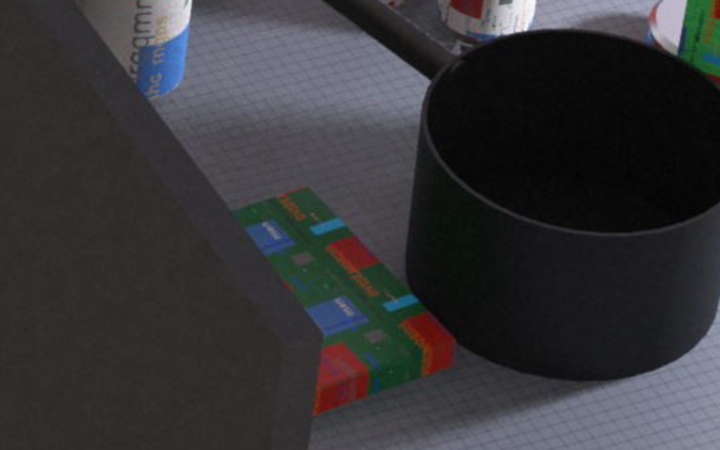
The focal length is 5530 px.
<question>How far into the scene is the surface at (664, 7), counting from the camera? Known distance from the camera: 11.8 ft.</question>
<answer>11.8 ft</answer>
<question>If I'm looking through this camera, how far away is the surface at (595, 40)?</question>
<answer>11.3 ft</answer>
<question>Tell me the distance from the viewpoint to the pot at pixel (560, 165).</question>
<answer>11.5 ft</answer>
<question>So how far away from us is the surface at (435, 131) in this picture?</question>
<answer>11.2 ft</answer>
